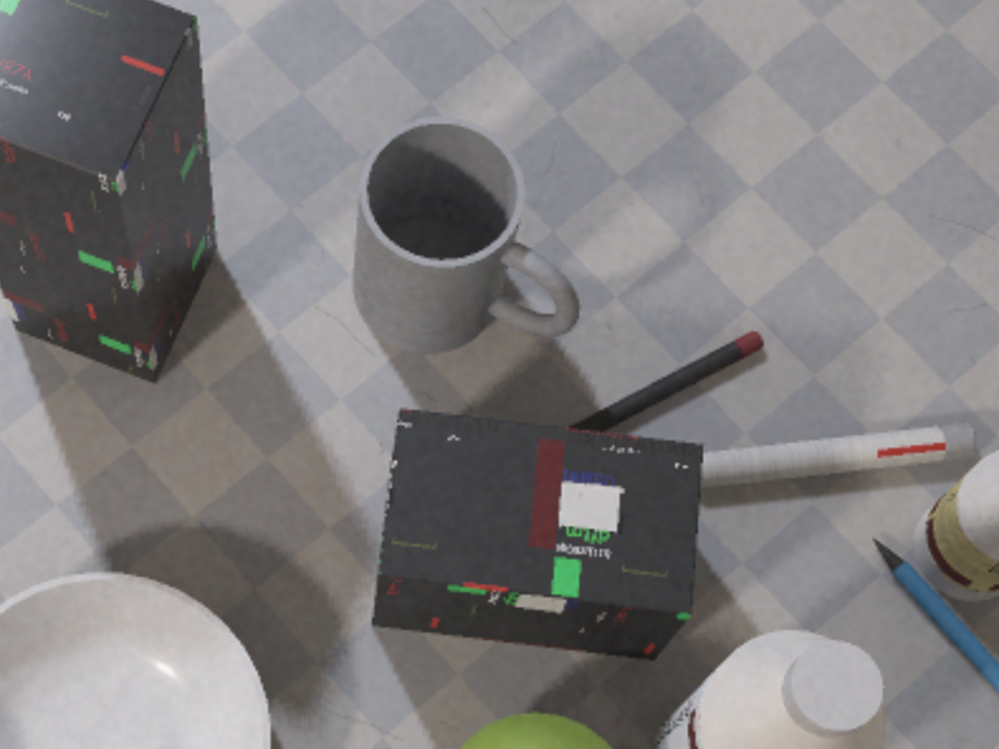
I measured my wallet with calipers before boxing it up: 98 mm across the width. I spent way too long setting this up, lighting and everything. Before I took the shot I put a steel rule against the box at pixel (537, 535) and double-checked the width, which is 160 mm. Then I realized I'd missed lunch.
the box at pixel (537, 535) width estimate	160 mm
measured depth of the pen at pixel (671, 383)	1136 mm
